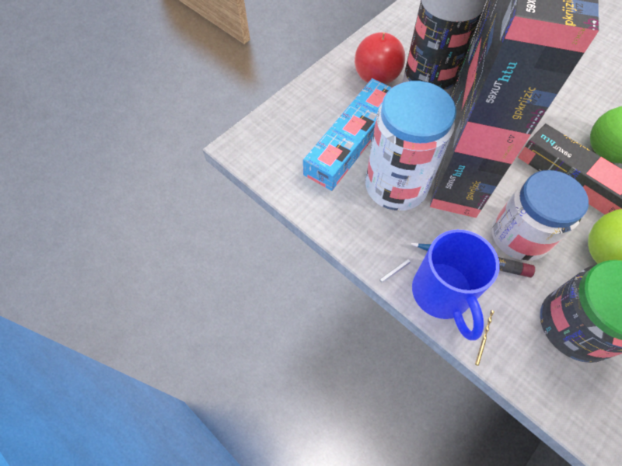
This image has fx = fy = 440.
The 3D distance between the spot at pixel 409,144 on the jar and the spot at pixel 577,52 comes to 16.2 centimeters.
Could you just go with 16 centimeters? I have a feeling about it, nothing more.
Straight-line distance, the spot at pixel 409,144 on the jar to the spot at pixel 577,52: 16.2 centimeters.
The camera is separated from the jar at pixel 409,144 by 45.3 centimeters.
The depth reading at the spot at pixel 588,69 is 68.6 centimeters.
